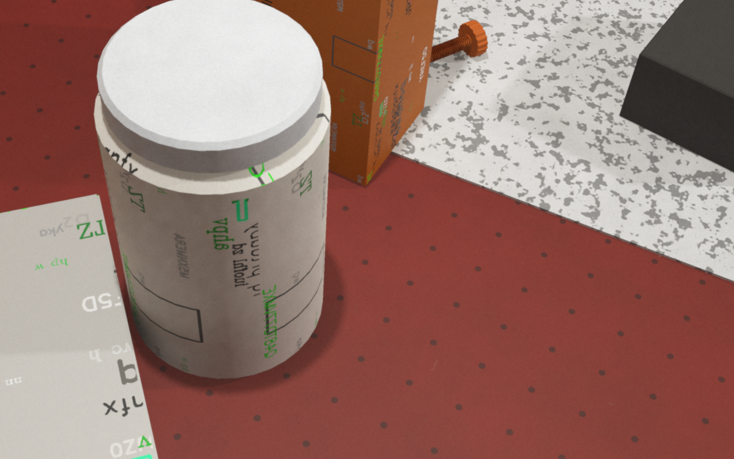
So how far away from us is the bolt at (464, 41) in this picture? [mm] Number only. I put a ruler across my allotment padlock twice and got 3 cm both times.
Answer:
592
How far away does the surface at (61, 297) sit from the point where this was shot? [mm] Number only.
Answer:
453
